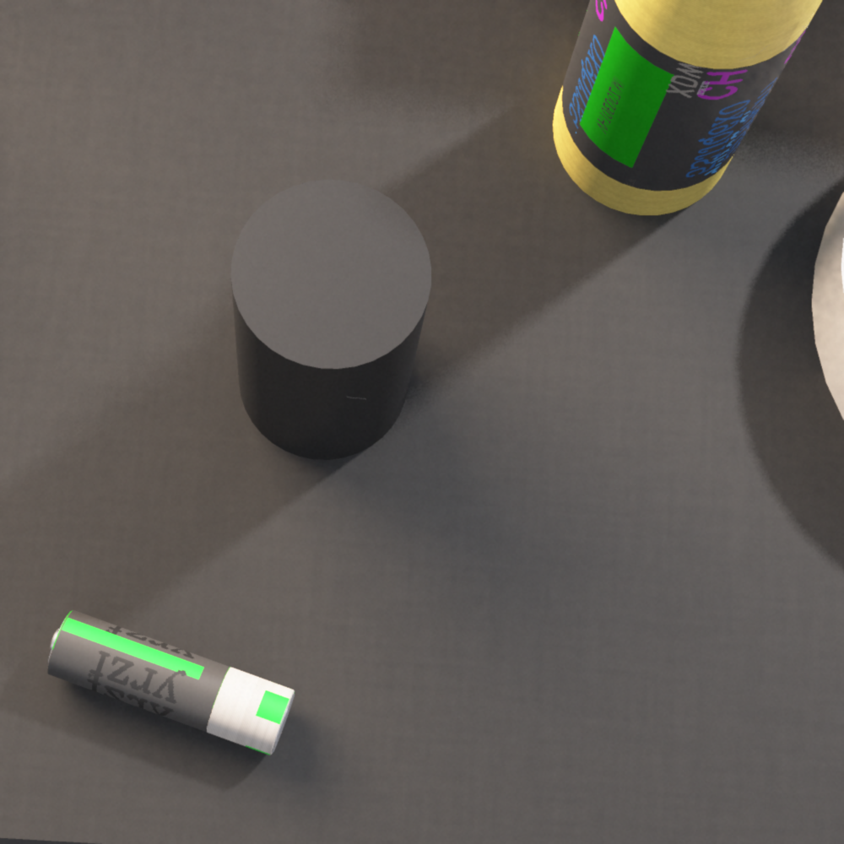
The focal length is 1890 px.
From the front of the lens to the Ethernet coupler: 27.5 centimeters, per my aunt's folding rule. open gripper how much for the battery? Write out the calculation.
Depth: about 39.2 cm
Endpoints: (156, 713), (180, 649)
Size in pixels = sqrt((180 - 156)^2 + (713 - 649)^2) = 68 px
Real size = depth * size in pixels / focal length = 39.2 * 68 / 1890 = 1.4 cm
